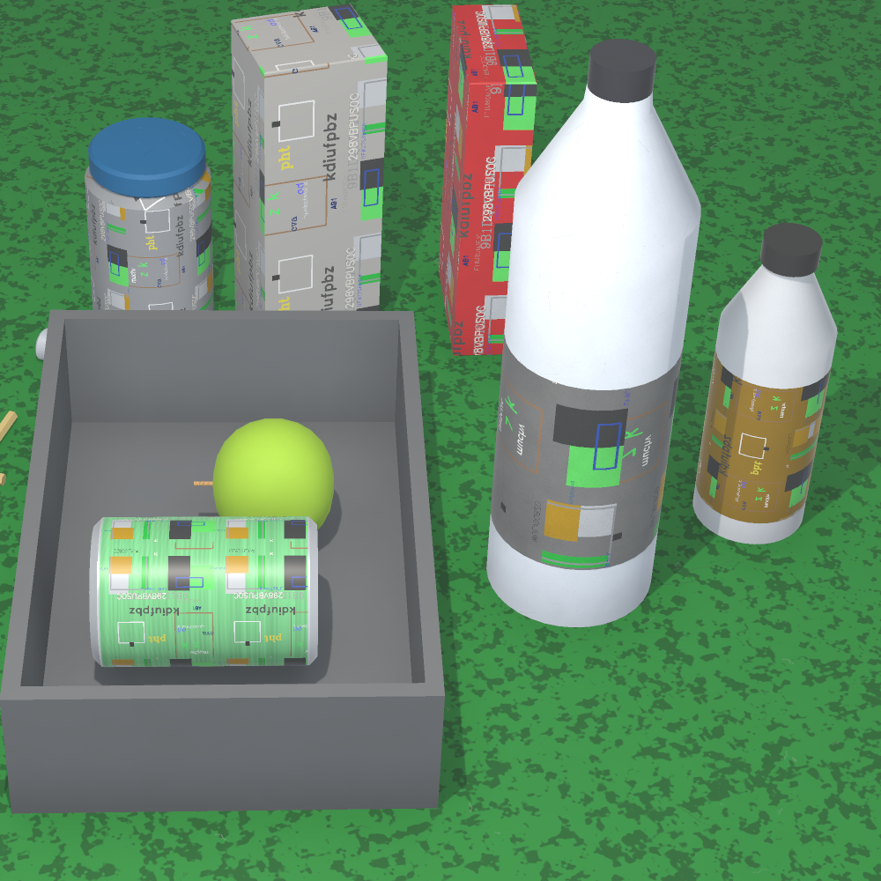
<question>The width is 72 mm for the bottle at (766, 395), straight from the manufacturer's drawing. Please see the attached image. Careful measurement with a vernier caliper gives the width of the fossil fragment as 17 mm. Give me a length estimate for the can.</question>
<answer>It's 132 mm long.</answer>
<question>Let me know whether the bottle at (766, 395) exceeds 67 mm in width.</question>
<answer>Yes.</answer>
